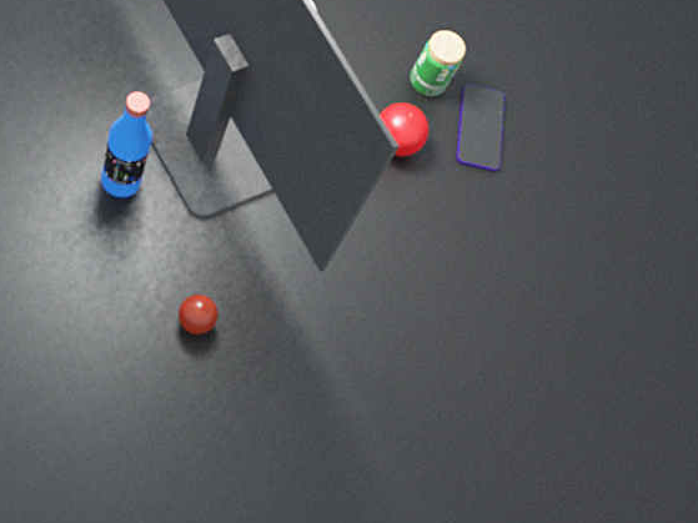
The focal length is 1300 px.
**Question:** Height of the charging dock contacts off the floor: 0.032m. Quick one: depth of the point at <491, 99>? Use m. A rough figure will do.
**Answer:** Close to 2.2m.

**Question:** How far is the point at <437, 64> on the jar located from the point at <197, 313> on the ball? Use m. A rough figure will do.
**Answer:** Looks like 0.6m.

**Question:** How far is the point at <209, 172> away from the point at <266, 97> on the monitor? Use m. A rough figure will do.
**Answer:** 0.3m

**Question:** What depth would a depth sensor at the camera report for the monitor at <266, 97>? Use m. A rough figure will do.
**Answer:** Looks like 1.8m.

